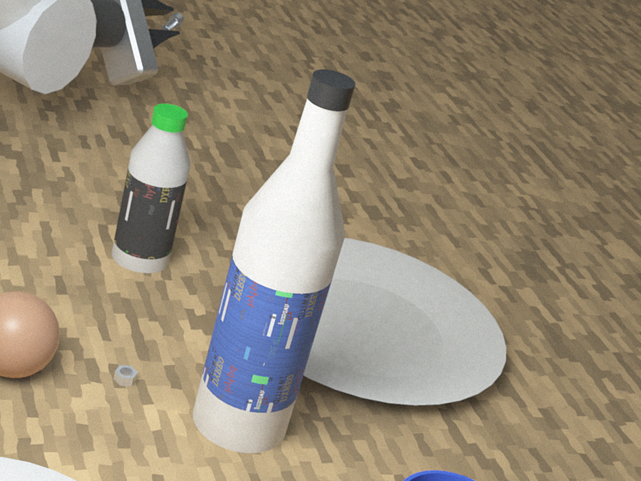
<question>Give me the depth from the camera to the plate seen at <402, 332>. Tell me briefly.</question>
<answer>Depth: 45.3 inches.</answer>
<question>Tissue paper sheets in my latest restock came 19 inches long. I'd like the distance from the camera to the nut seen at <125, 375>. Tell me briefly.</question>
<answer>Approximately 38.7 inches.</answer>
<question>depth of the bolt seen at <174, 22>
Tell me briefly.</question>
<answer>Somewhere near 56.8 inches.</answer>
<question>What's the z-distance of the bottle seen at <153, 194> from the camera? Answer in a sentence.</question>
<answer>I'd say 43.1 inches.</answer>
